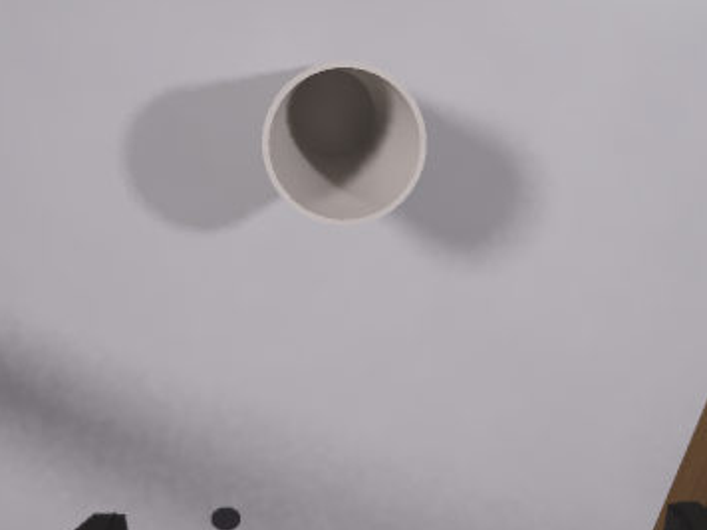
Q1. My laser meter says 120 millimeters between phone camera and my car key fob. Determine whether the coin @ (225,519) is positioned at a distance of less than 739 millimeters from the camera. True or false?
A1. true

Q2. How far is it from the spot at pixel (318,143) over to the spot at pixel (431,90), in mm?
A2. Roughly 74 millimeters.

